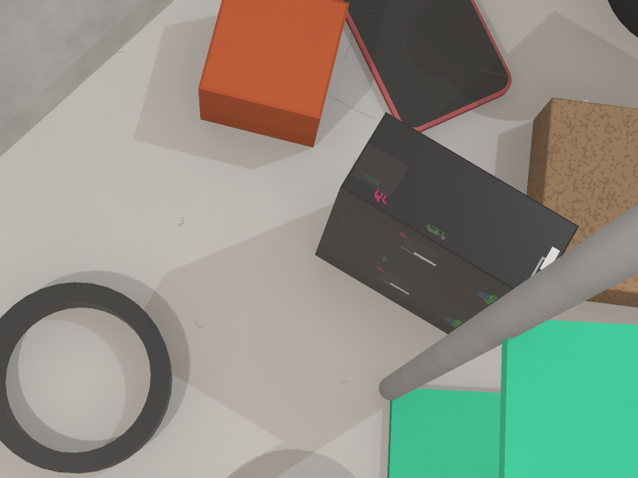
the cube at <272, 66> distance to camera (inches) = 27.5
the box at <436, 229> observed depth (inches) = 22.7
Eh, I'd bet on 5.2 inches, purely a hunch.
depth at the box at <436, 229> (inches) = 22.7
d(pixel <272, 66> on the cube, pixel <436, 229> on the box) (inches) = 6.5
